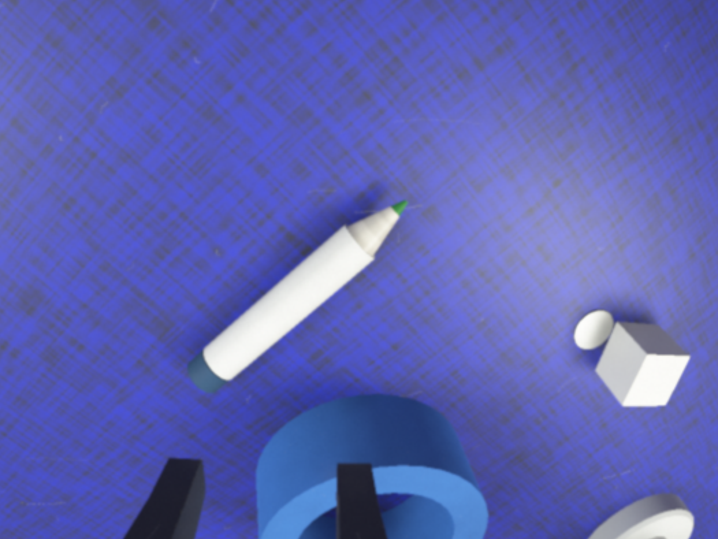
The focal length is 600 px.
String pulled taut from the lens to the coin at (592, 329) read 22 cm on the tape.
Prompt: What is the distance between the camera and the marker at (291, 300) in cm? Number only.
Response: 17.9

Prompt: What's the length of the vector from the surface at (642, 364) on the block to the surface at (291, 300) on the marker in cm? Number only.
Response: 13.2

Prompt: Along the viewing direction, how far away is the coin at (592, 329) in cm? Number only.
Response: 22

